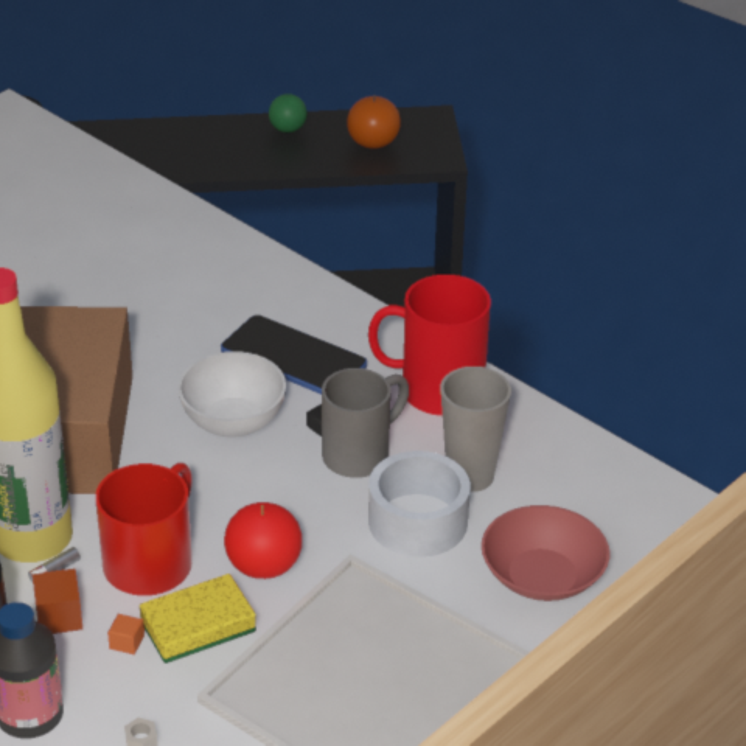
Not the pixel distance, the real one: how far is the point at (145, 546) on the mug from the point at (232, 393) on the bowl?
0.29 metres.
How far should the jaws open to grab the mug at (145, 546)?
0.08 metres.
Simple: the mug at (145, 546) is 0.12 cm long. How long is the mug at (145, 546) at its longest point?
Roughly 0.12 metres. The 0.12 cm figure must have the wrong number or unit.
